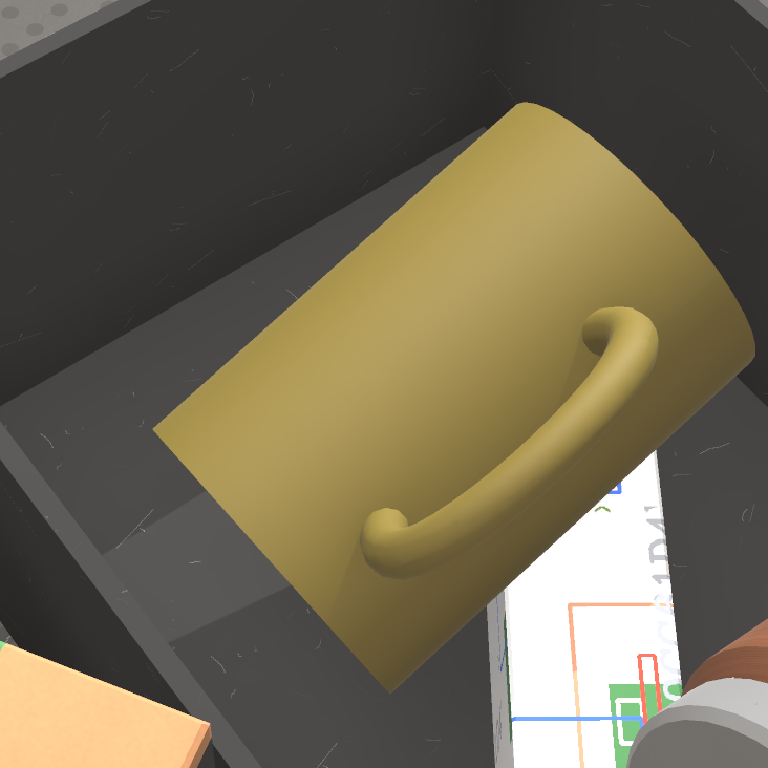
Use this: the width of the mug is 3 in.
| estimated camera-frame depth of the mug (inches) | 16.1 |
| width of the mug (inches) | 3 |
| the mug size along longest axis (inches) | 4.3 |
